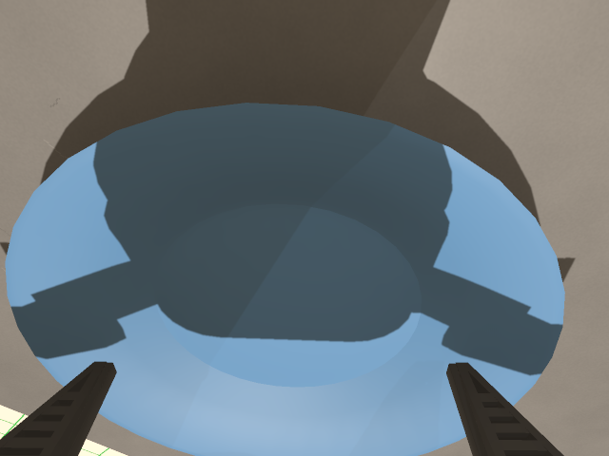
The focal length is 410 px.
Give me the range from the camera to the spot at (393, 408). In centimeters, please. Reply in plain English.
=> Depth: 15.8 centimetres.
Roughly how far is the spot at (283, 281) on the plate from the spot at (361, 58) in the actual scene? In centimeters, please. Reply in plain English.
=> ~6.9 centimetres
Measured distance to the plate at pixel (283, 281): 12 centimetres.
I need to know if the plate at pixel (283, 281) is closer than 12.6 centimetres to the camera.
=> Yes.
